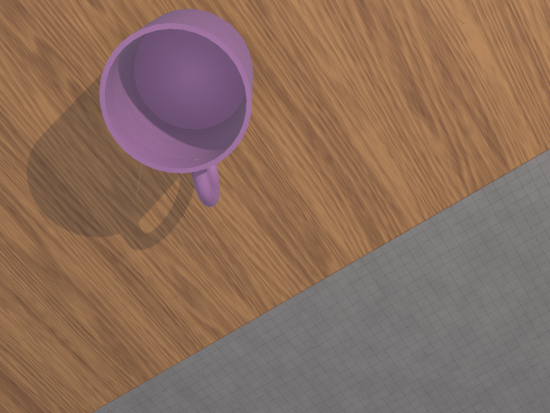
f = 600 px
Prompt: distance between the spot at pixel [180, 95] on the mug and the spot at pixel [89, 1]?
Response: 8.4 cm

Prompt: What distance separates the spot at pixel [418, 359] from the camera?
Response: 134.9 cm

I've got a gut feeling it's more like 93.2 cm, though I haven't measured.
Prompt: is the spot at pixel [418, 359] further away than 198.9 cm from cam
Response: no

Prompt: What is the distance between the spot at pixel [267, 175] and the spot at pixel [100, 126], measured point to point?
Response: 12.6 cm

